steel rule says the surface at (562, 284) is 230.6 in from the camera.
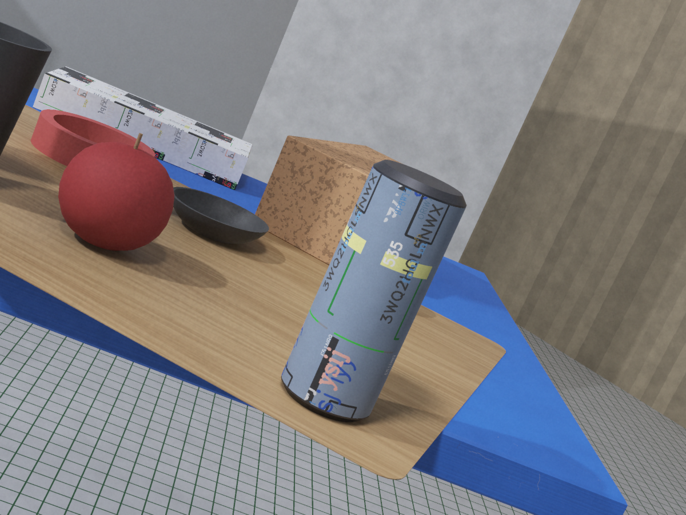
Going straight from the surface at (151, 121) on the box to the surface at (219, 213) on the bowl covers 9.6 in.
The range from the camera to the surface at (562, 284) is 230.6 in.
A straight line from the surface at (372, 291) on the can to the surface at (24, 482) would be 74.3 in long.
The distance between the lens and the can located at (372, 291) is 28.2 in.
